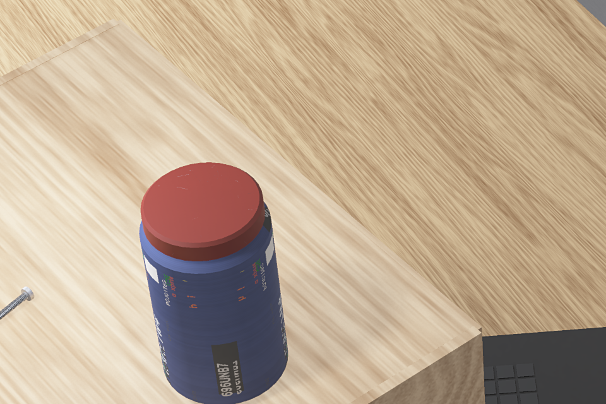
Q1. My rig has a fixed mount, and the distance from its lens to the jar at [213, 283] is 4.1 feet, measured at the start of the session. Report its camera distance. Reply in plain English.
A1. The jar at [213, 283] has a depth from the camera of 4.1 feet.

